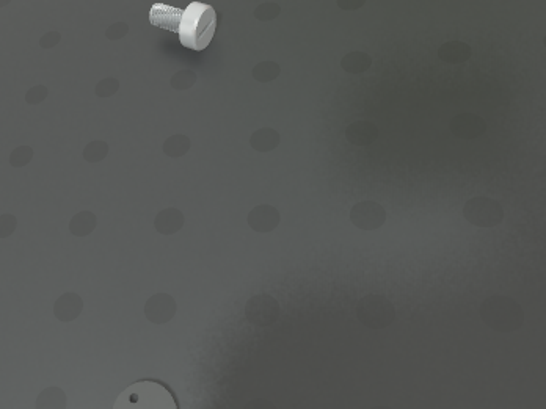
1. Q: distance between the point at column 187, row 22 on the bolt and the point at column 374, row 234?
14.7 cm.
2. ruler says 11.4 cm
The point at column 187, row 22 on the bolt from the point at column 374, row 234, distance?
11.4 cm.
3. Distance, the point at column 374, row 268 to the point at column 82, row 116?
13.5 cm.
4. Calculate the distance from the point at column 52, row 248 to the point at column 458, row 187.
14.4 cm.
